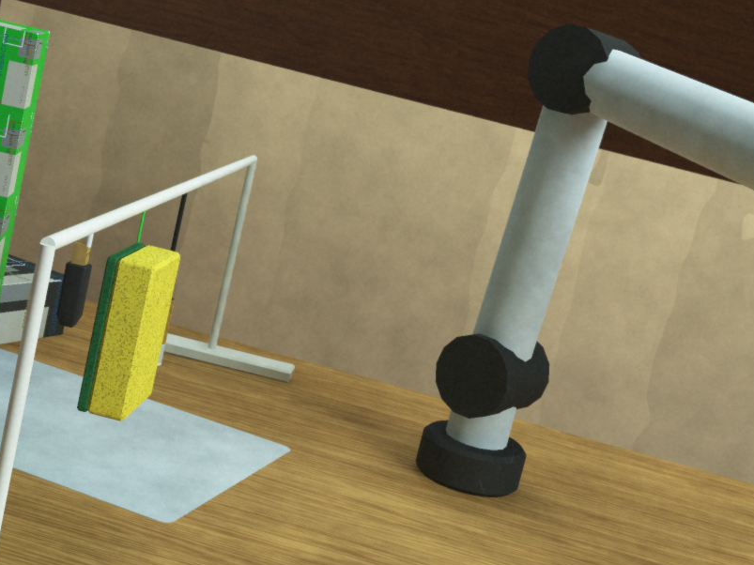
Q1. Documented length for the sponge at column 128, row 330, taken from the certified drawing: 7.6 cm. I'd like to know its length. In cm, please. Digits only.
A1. 7.6

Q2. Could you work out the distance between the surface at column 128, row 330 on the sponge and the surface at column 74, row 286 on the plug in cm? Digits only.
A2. 4.8

